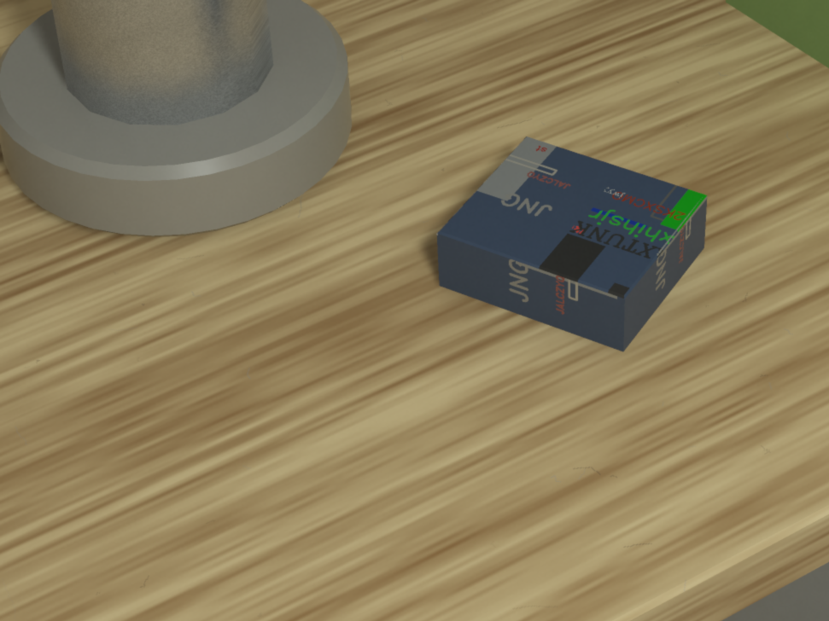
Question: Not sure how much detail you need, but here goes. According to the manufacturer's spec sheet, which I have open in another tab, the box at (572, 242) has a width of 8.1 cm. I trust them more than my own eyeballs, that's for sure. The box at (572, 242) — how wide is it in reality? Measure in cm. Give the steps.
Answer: Actual span = 8.1 cm (your figure)
No estimate is needed, so the answer is 8.1 cm.
